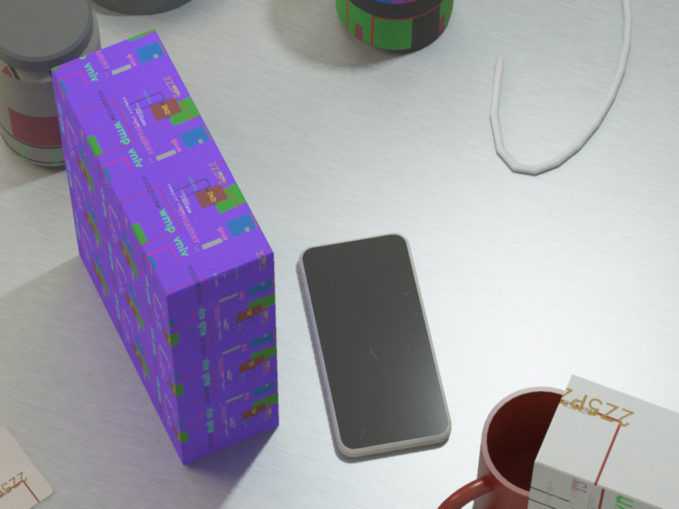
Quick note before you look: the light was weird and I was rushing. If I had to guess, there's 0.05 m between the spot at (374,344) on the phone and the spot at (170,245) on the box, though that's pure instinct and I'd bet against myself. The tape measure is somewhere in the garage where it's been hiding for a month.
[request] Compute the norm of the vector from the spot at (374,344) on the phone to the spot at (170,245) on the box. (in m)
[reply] 0.23 m.
